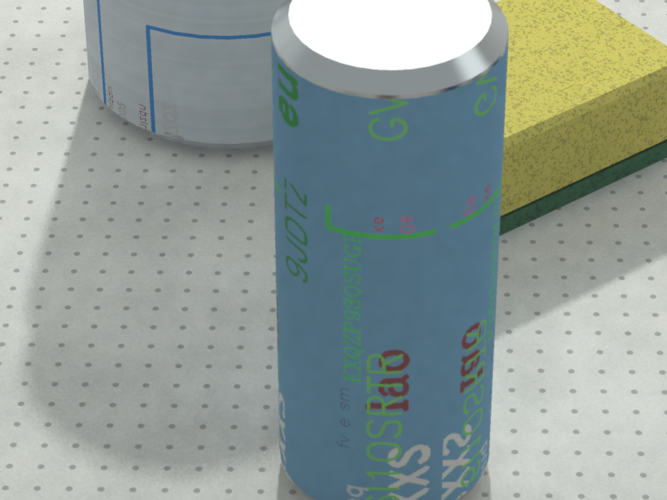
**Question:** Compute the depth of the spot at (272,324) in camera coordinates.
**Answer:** About 0.69 m

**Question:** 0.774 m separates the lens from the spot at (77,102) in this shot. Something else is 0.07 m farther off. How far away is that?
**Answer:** 0.844 m

